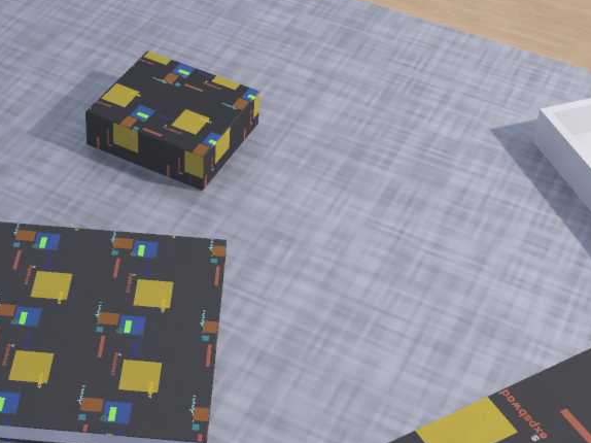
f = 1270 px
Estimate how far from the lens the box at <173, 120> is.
0.778 m.
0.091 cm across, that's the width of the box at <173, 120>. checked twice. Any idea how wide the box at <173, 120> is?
It looks closer to 0.091 m, so I'd double-check that 0.091 cm.
